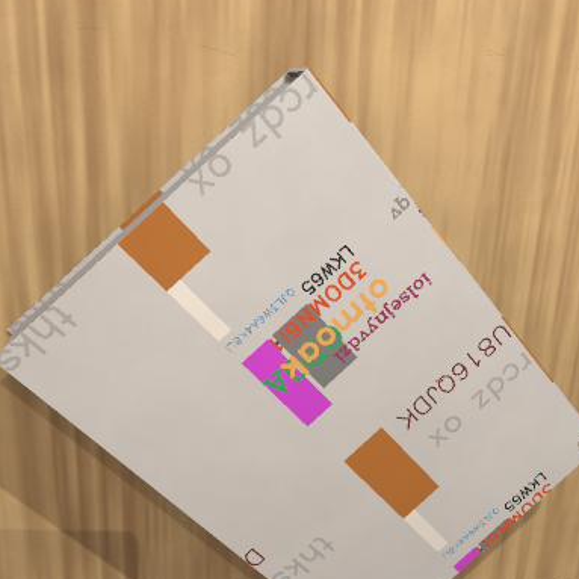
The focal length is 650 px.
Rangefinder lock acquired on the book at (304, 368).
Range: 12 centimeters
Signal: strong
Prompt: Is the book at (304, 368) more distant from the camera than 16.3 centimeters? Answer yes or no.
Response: no

